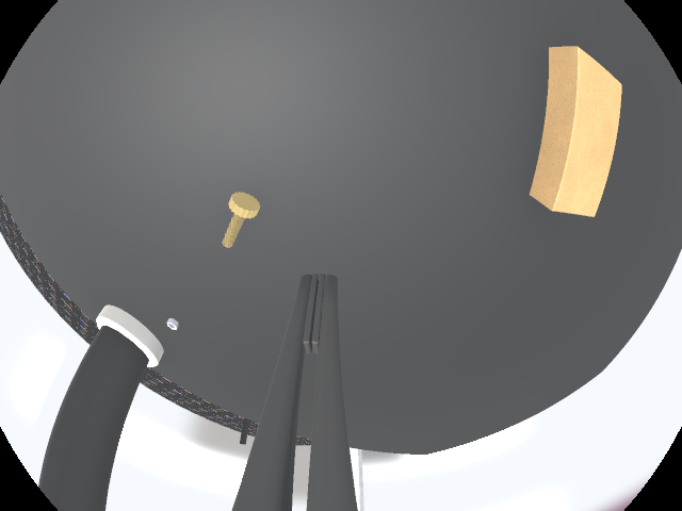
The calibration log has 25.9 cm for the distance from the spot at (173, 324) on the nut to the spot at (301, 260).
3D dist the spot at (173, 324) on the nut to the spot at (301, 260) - 25.9 cm
